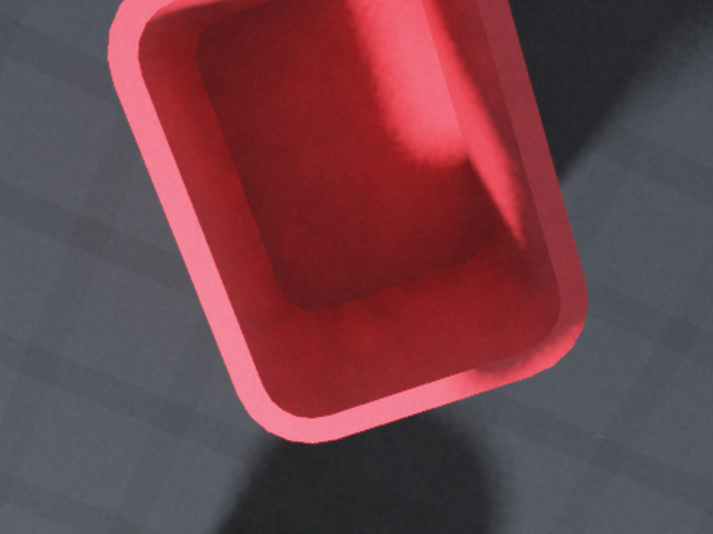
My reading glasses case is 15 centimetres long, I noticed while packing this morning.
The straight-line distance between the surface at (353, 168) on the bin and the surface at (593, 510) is 13.1 centimetres.
